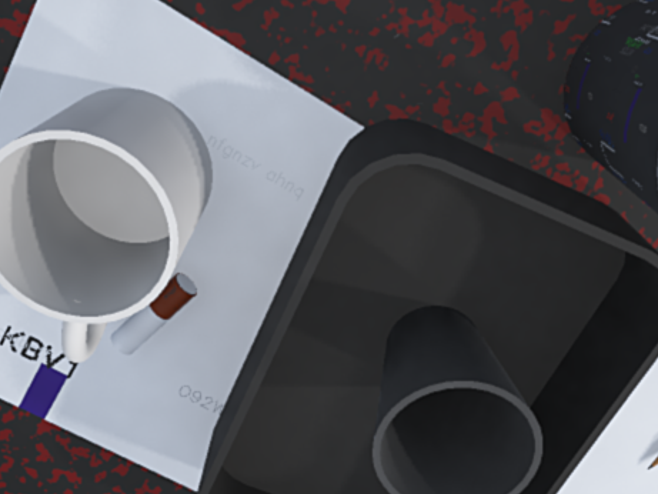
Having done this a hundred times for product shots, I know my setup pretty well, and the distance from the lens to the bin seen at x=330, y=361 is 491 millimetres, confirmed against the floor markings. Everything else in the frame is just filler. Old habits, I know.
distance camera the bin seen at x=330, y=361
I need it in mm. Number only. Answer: 491
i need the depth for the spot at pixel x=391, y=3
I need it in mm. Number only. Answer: 405
